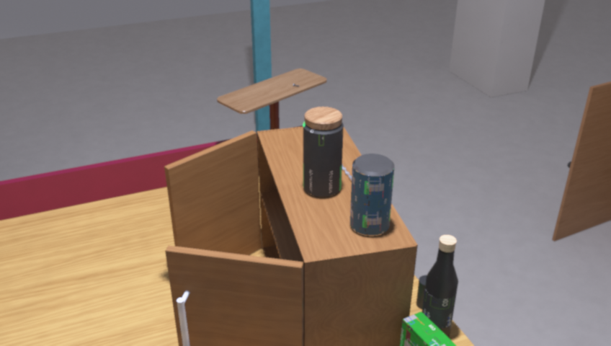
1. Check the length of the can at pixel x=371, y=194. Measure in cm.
~13.4 cm
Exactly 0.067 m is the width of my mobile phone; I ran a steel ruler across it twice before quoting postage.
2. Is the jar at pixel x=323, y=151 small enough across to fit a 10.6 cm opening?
yes
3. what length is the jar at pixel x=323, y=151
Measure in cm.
~15.8 cm
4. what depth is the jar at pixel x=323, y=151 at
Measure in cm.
~107.9 cm
